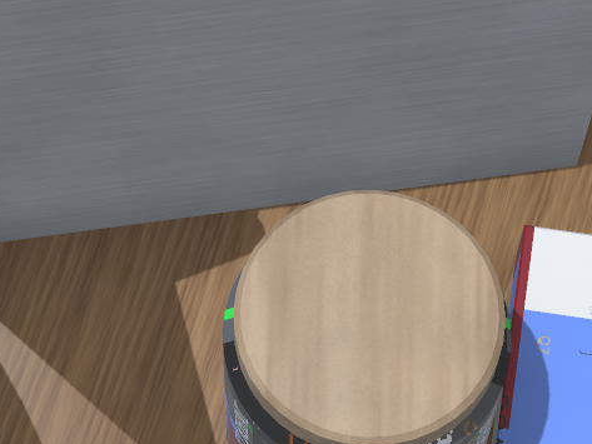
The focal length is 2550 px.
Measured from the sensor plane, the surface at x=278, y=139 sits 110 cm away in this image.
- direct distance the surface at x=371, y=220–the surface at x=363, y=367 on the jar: 6.1 cm.
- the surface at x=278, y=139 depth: 110 cm.
